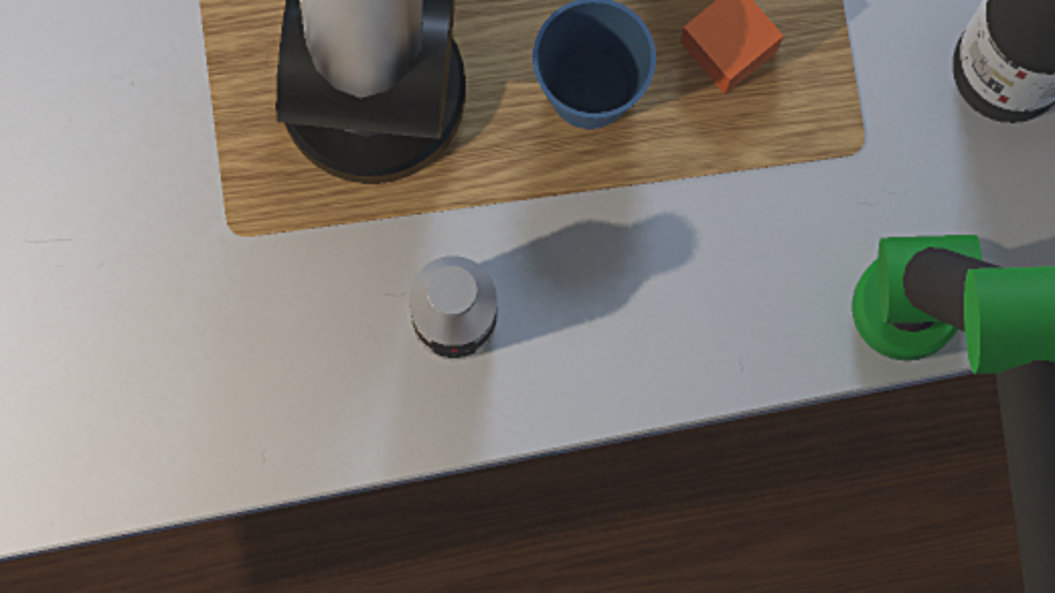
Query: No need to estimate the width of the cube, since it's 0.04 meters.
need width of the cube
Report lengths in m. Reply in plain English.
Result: No need to estimate: it's 0.04 meters.
